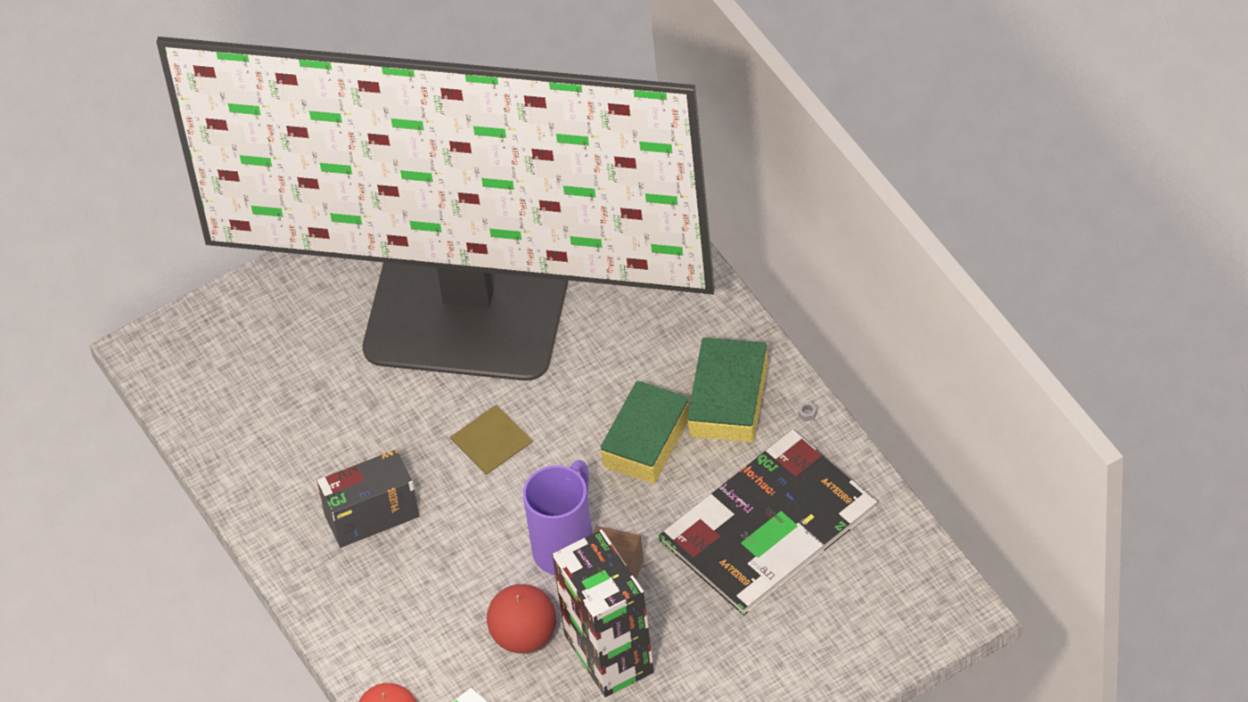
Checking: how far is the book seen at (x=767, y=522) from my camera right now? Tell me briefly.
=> Maybe 5.1 meters.
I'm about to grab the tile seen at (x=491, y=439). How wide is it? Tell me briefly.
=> Somewhere near 0.07 meters.
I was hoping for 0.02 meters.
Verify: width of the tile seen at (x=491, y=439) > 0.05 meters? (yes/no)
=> Yes
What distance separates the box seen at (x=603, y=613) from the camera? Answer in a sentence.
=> The camera is 4.87 meters from the box seen at (x=603, y=613).
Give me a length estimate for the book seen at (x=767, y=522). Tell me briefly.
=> 0.21 meters end to end.
